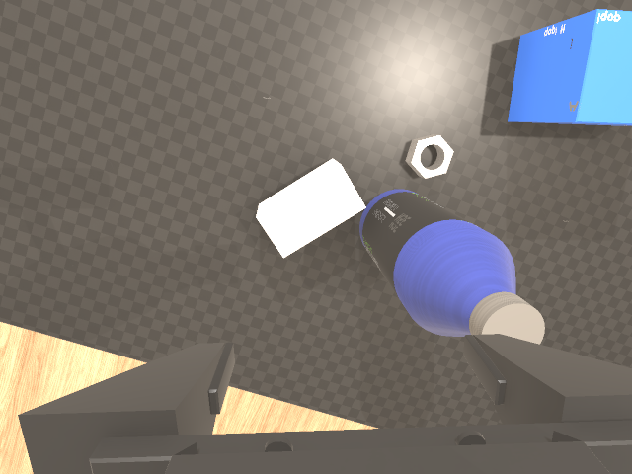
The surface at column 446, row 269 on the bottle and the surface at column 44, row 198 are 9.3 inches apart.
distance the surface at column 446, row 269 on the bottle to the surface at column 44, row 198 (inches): 9.3
